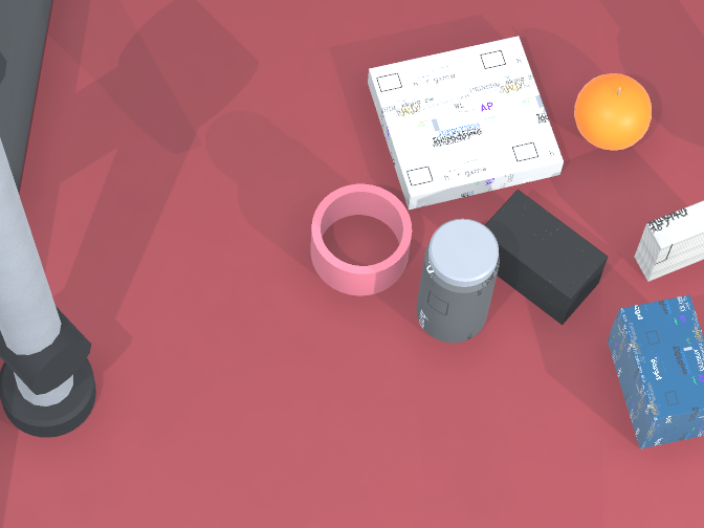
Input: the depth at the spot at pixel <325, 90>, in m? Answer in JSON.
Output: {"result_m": 2.05}
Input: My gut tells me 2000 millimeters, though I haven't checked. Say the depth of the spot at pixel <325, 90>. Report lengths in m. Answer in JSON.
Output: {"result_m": 2.05}
